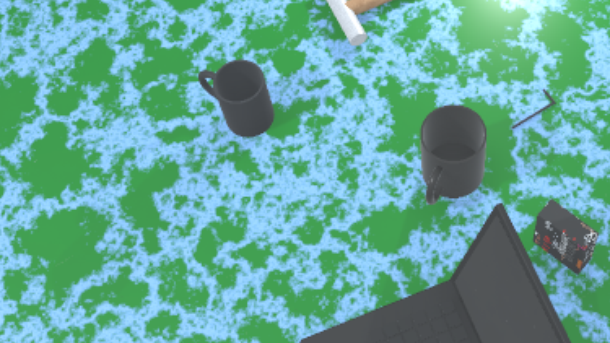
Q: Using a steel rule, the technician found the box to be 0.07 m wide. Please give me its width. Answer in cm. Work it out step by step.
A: Actual size ≈ 7.0 cm (as stated)
No estimate is needed, so the answer is 7.0 cm.
